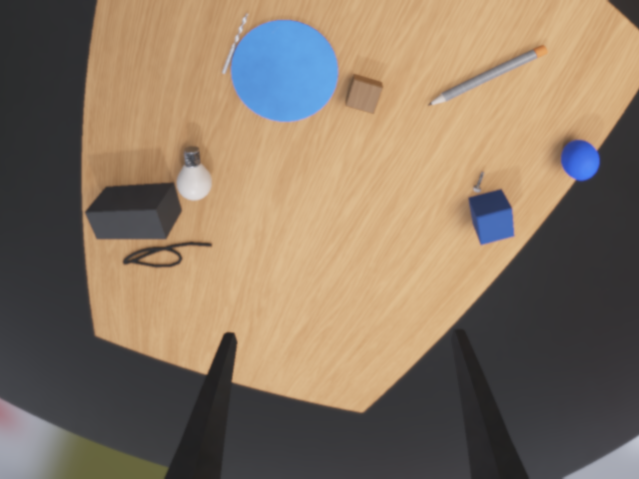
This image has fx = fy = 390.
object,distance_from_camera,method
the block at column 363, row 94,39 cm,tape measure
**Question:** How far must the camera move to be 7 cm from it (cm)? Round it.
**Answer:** 32 cm

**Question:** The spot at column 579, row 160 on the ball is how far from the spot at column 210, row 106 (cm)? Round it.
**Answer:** 44 cm

